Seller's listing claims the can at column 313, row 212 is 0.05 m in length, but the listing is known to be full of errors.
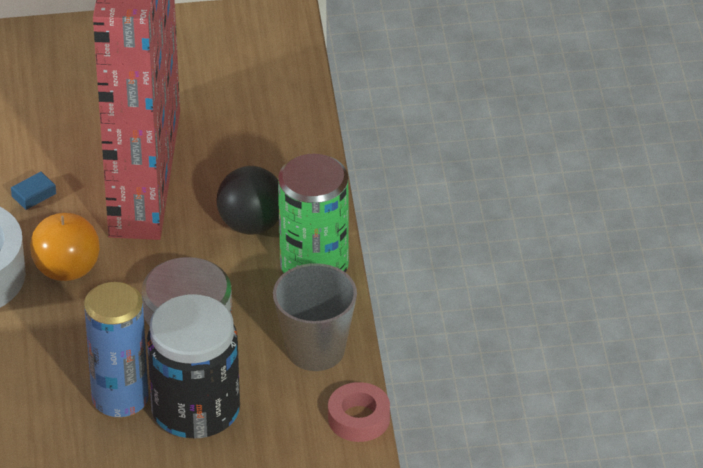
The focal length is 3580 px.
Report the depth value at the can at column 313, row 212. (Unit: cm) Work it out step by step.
Real size ≈ 10.5 cm
Endpoints: (312, 154), (314, 263)
Apparent size = √((314 − 312)² + (263 − 154)²) = 109 px
Distance from the camera = focal length × real size / apparent size = 3580 × 10.5 / 109 = 344.9 cm
